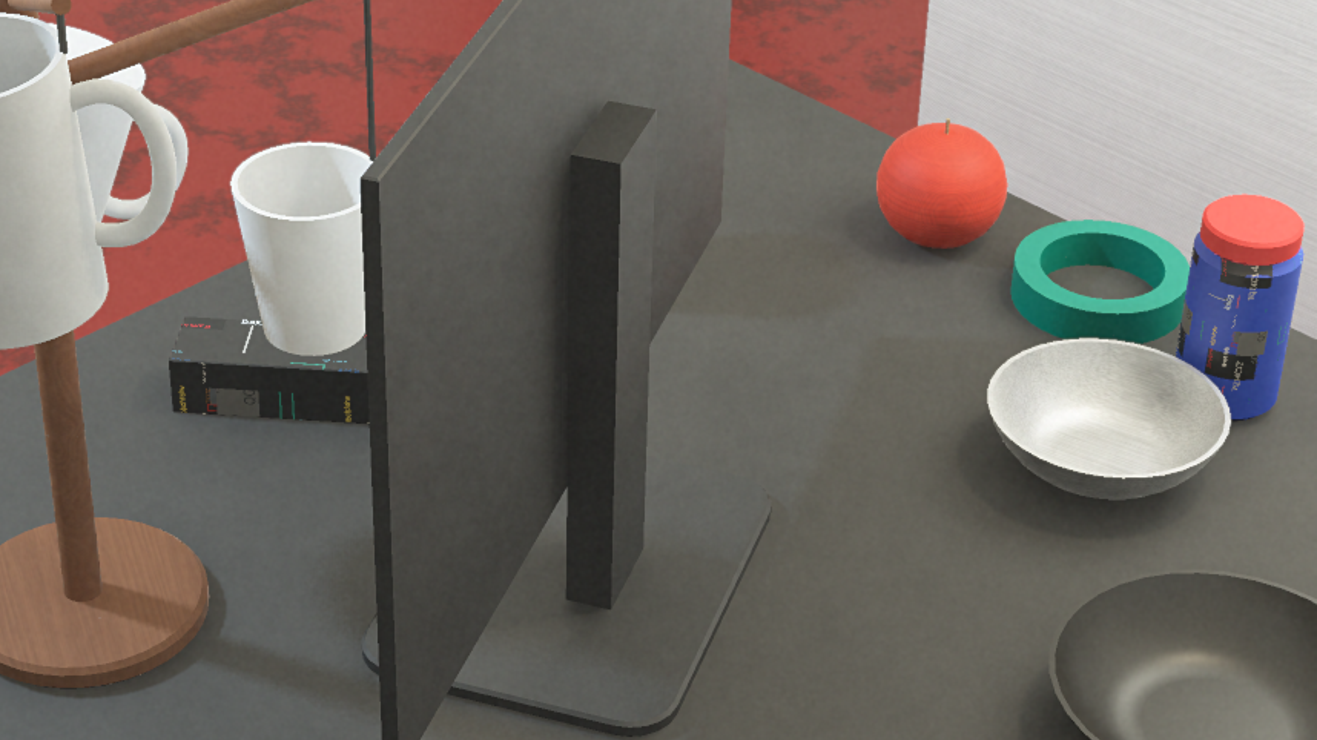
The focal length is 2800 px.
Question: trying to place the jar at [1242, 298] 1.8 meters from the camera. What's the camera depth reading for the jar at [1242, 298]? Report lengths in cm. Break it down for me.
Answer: Physical size ~ 5.9 cm
Opposite edges: (1186, 298), (1292, 315)
Apparent size = sqrt((1292 - 1186)**2 + (315 - 298)**2) = 107 px
Depth = focal length * physical size / apparent size = 2800 * 5.9 / 107 = 154.4 cm
